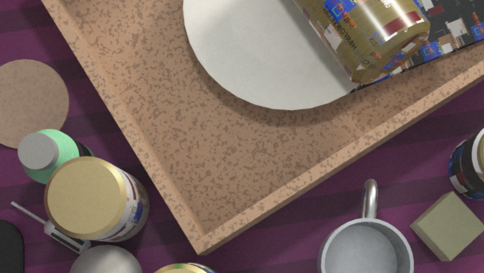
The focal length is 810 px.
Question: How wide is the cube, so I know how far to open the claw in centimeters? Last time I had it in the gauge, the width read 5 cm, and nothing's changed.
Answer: 5 cm wide.

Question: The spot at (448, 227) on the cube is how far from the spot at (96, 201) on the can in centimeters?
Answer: 30.3 cm

